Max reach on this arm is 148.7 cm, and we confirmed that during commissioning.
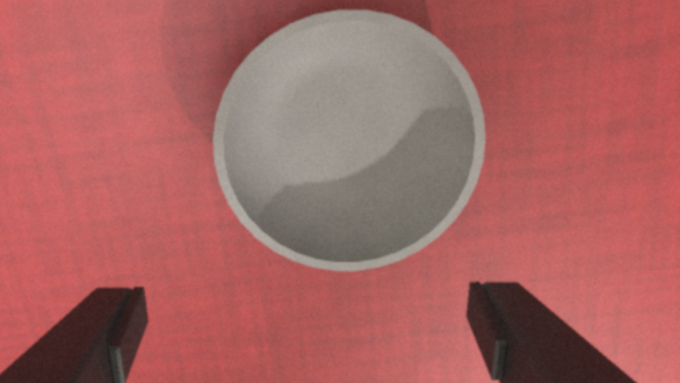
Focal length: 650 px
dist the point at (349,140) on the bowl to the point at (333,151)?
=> 0.6 cm
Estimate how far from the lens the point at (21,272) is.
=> 22.4 cm
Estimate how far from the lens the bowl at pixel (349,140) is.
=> 20.9 cm
